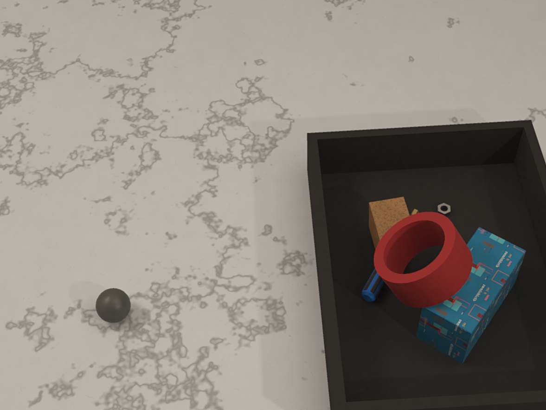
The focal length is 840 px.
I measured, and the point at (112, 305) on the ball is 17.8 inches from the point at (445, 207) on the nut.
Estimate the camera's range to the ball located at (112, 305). 39.5 inches.
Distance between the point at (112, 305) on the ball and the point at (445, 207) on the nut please 17.8 inches.
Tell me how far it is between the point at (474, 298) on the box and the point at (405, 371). 4.6 inches.
